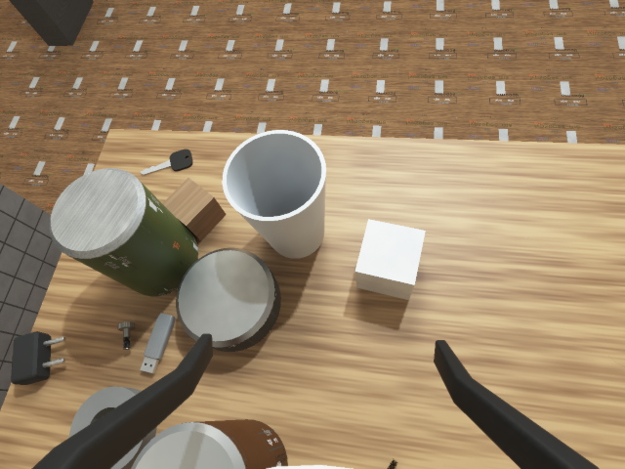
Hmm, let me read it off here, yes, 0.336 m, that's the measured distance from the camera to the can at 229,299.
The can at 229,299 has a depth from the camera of 0.336 m.
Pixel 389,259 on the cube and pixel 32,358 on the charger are 0.315 m apart.
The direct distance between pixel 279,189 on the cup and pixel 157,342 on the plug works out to 0.171 m.
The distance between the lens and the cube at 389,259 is 0.321 m.
